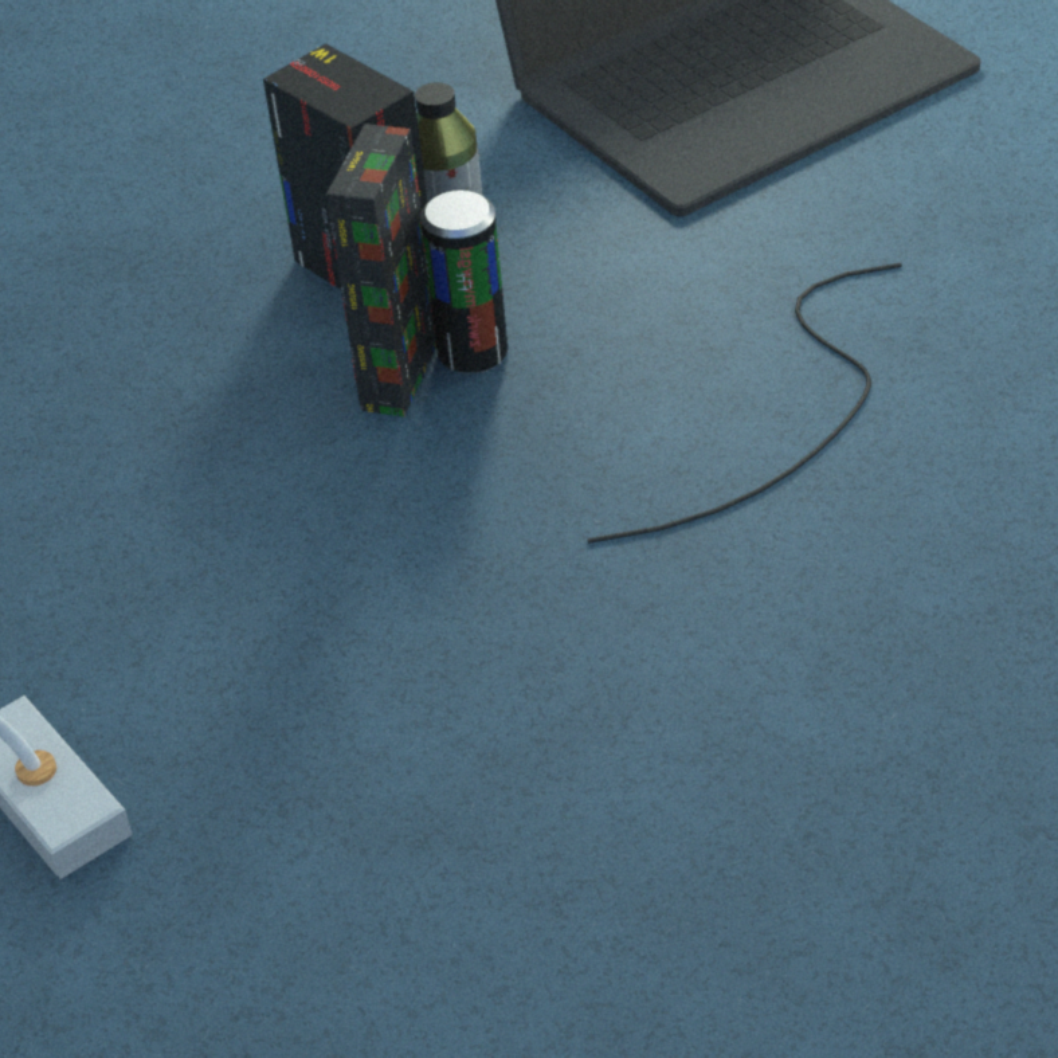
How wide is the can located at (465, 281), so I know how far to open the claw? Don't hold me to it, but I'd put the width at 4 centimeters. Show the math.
Depth ≈ 165.2 cm
Endpoints: (429, 286), (501, 278)
Span in the image = √((501 − 429)² + (286 − 278)²) = 72 px
Focal length ≈ 2310 px
Physical span = depth × span in the image / focal length = 165.2 × 72 / 2310 = 5.1 cm
